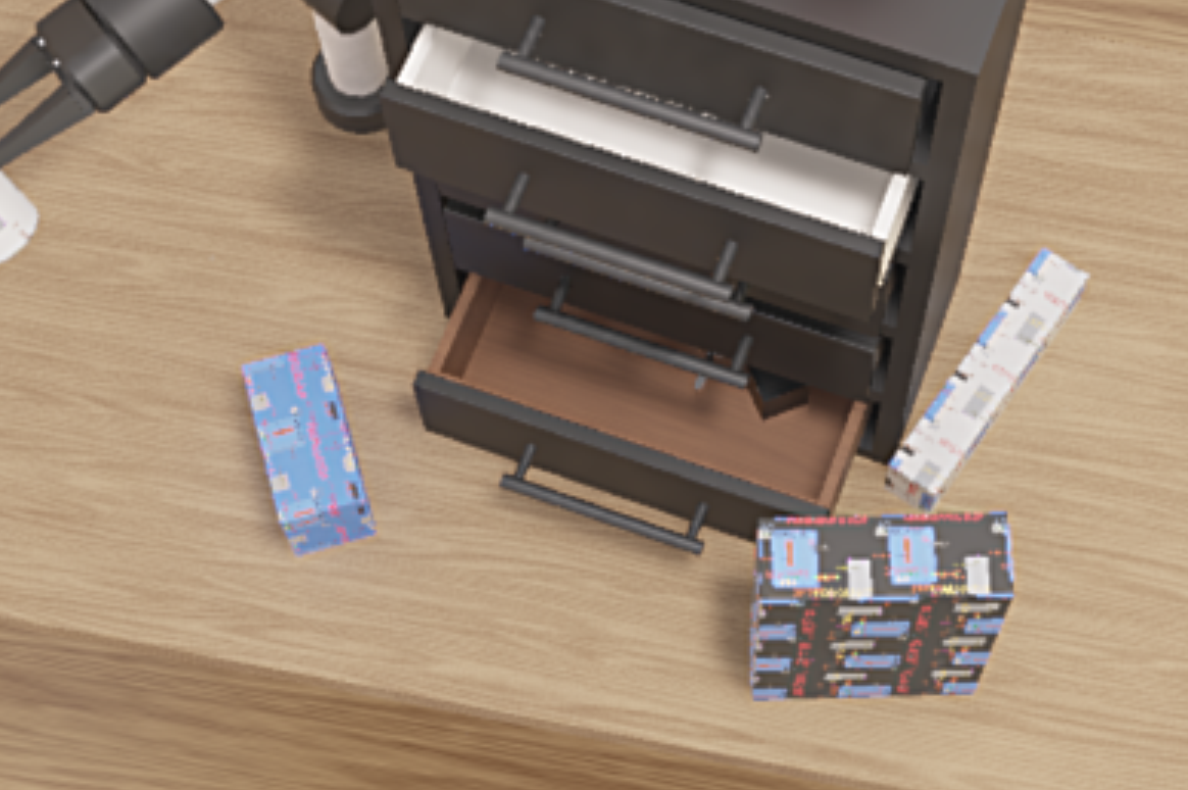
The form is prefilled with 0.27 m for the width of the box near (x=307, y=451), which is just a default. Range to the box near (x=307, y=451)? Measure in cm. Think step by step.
Real size: about 5.8 cm
Edge pixels: (267, 461), (350, 439)
Size in the image = sqrt((350 - 267)^2 + (461 - 439)^2) = 86 px
Focal length: about 2320 px
Distance = focal length * real size / size in the image = 2320 * 5.8 / 86 = 156.5 cm
